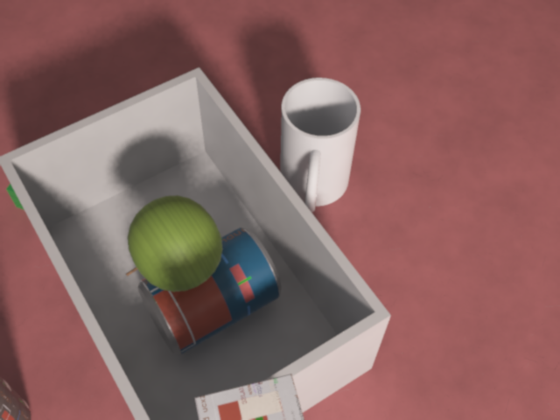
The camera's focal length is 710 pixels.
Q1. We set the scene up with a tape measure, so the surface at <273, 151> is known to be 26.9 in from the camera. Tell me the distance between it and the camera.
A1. The depth is 26.9 in.

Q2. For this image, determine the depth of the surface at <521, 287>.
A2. It's 24 in away.

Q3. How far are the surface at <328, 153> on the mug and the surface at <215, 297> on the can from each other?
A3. Straight line: 5.9 in.

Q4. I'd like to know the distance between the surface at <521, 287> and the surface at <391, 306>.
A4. 4.5 in

